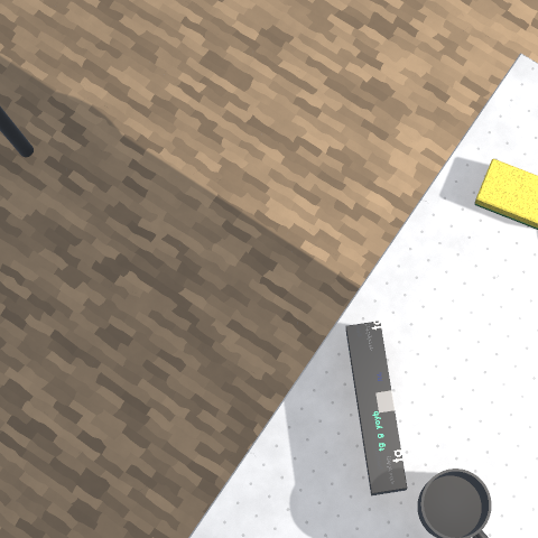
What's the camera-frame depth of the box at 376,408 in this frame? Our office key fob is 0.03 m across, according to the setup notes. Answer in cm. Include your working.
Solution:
Physical size ≈ 4.2 cm
Edges: (358, 410), (393, 405)
Size in the image = √((393 − 358)² + (410 − 405)²) = 35 px
Focal length ≈ 1090 px
Distance from the camera = focal length × physical size / size in the image = 1090 × 4.2 / 35 = 130.8 cm
